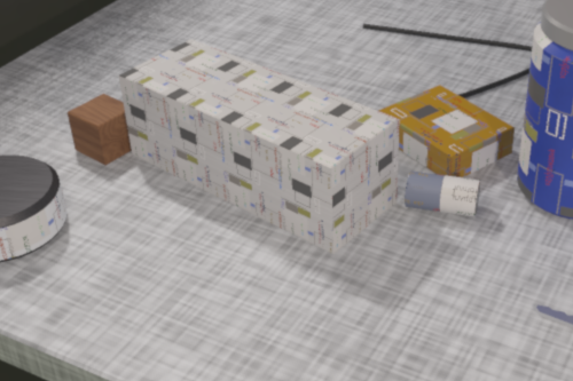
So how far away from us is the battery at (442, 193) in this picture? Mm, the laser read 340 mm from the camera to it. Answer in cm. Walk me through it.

Distance = 34.0 cm (as stated)
Answer: 34.0 cm
